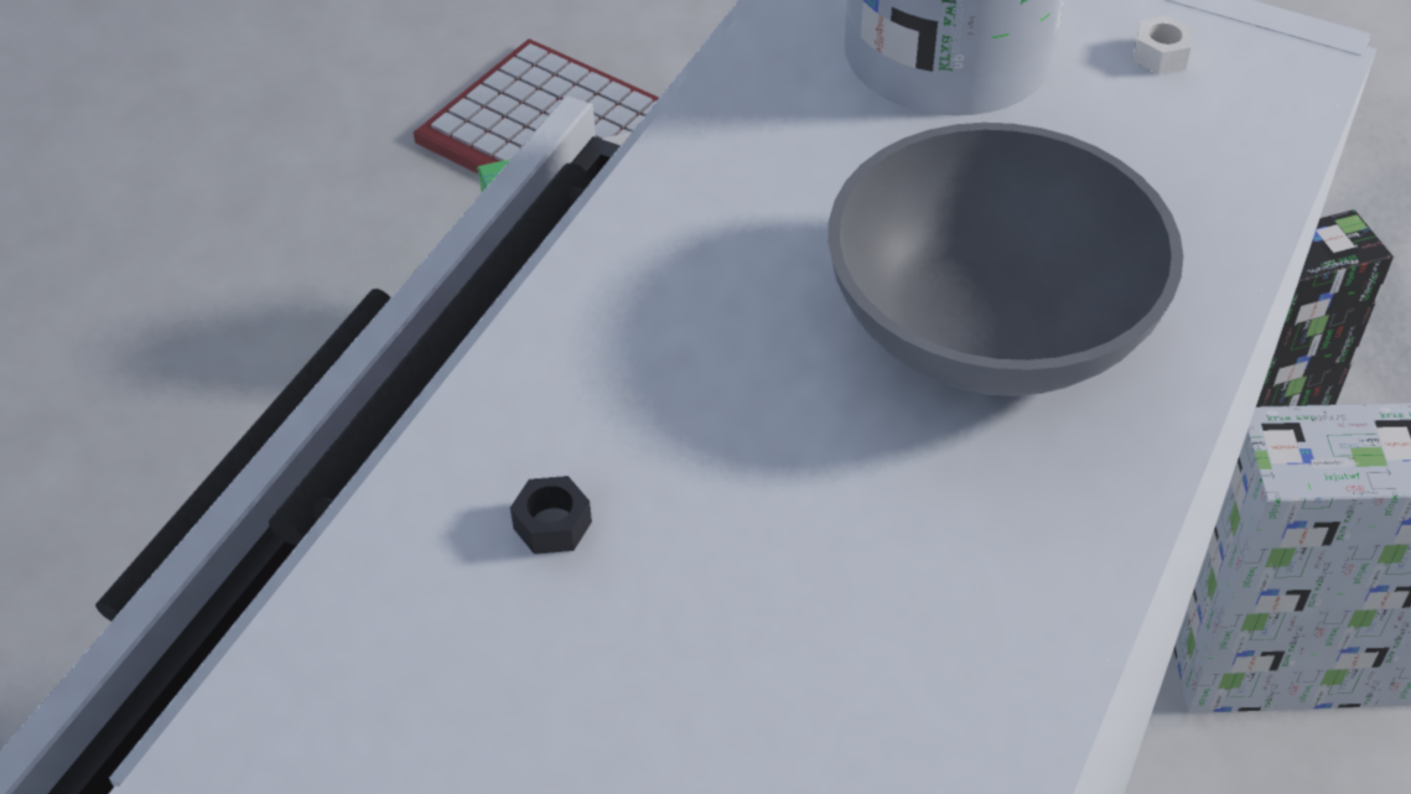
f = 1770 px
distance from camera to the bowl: 473mm
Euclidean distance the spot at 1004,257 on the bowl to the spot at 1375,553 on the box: 465mm
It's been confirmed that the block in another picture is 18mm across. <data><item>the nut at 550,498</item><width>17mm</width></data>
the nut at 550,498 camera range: 398mm
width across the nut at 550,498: 17mm
